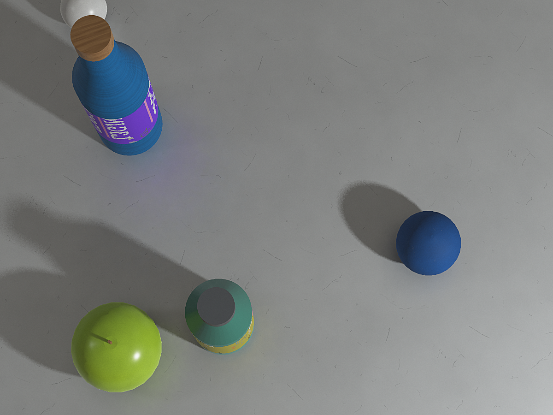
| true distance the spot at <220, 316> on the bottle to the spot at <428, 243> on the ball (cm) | 20 |
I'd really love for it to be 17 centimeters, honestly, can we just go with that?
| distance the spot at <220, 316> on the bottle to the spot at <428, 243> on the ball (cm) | 20 |
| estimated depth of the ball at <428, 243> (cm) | 101 |
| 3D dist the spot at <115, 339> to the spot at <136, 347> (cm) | 2 |
